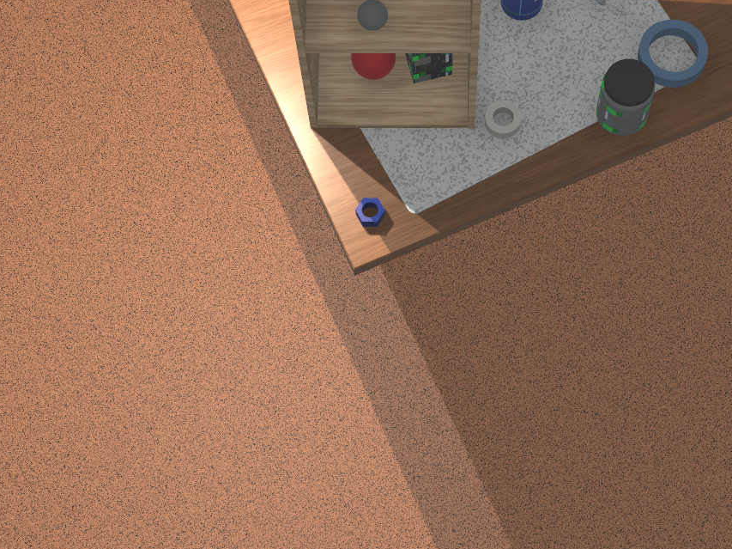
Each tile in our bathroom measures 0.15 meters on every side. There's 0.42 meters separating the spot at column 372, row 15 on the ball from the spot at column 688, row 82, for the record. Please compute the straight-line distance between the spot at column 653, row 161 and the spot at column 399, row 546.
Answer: 0.74 meters.
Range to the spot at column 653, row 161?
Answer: 2.59 meters.
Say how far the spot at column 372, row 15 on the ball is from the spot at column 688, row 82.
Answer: 0.42 meters.
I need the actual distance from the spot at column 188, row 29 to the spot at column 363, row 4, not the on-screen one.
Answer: 1.07 meters.
